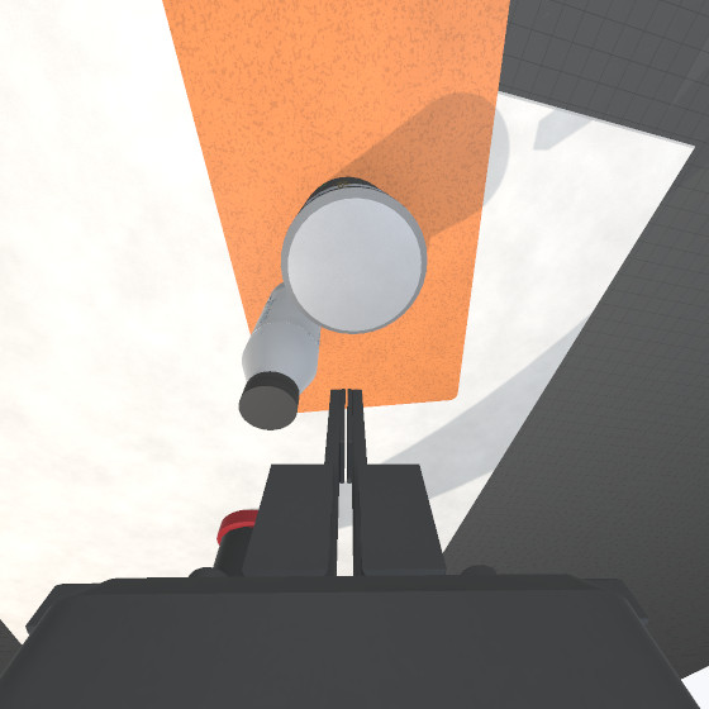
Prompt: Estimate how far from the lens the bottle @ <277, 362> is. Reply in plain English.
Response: It's roughly 17.7 cm from the lens.

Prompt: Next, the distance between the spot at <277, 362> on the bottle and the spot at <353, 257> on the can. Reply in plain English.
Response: I'd say 7 cm.

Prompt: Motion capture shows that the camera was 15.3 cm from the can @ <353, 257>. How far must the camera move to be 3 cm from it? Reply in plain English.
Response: It works out to 12.3 cm.

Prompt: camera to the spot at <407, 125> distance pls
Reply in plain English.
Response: That's 21.7 cm.

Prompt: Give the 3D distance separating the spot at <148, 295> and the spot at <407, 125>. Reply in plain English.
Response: Straight line: 23.8 cm.

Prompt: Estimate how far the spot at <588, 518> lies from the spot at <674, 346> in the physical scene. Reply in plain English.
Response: It comes to 107.1 cm.

